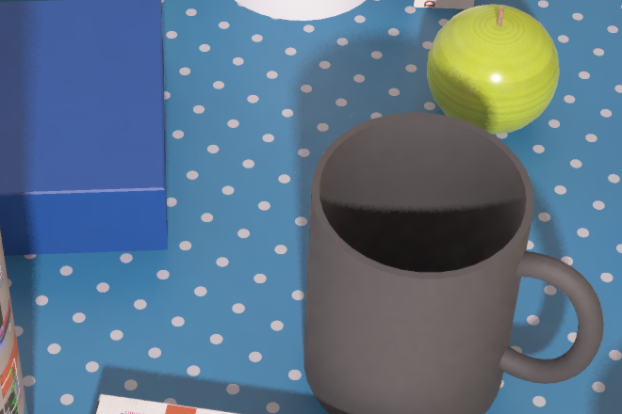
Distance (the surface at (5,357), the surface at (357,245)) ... 17 centimeters
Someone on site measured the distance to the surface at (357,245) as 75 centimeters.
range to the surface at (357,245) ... 75 centimeters
